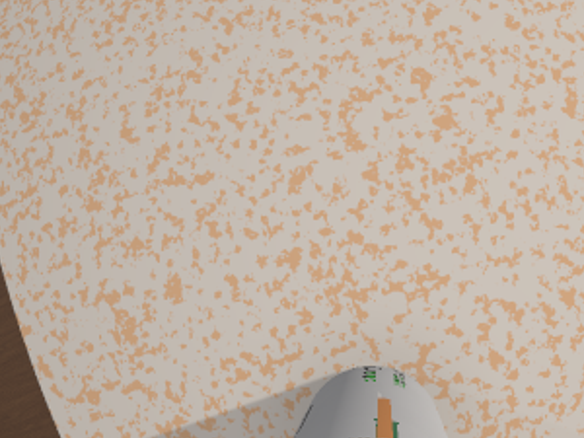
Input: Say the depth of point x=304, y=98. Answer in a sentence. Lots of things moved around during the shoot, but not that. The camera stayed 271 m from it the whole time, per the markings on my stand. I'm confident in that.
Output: That 271 m doesn't fit this picture. I'd estimate 271 millimeters.
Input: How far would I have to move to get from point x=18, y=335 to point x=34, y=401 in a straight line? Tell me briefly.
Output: Estimated: 171 millimeters.
